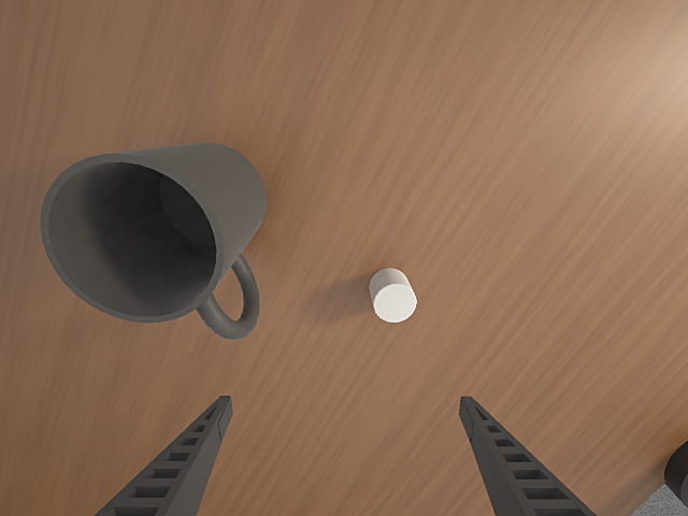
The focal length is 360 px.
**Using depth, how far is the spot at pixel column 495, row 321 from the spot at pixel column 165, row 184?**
0.252 m or so.

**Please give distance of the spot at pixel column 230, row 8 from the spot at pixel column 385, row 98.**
The distance is about 0.099 m.

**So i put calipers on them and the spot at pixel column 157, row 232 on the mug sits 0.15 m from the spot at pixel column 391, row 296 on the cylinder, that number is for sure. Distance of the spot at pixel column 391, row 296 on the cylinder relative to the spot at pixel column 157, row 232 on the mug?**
Straight line: 0.15 m.

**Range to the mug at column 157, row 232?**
0.218 m from the camera.

